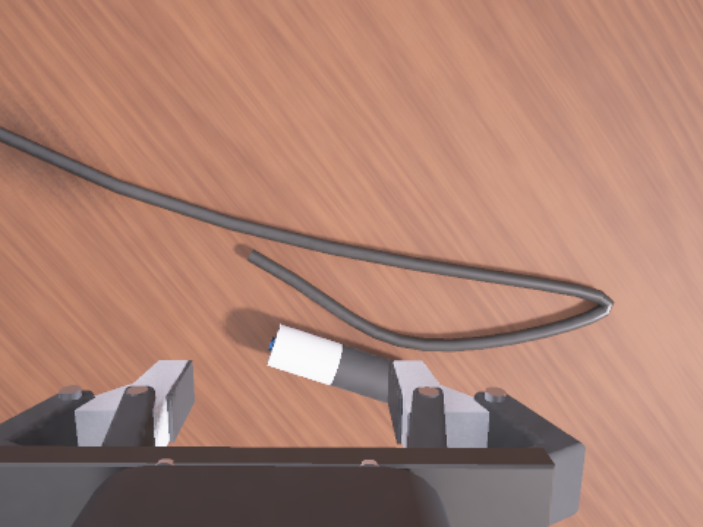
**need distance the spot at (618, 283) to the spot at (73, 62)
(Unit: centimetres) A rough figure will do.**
approximately 25cm

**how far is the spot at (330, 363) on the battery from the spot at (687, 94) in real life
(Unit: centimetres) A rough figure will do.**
approximately 18cm

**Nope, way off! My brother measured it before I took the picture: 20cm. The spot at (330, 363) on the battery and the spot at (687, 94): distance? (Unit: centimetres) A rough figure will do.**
20cm

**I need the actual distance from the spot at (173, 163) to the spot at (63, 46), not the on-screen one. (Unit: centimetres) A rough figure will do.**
approximately 7cm

